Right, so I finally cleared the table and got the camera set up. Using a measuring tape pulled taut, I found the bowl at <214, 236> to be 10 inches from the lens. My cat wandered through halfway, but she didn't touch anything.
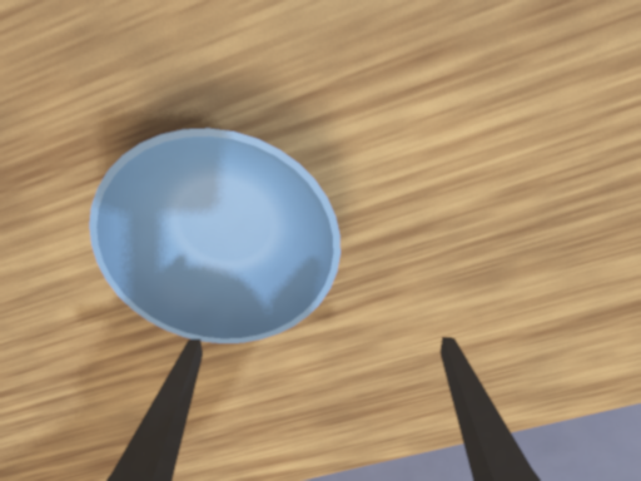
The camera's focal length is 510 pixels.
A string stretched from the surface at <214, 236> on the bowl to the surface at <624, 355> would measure 10 inches.
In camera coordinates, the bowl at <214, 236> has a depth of 10 inches.
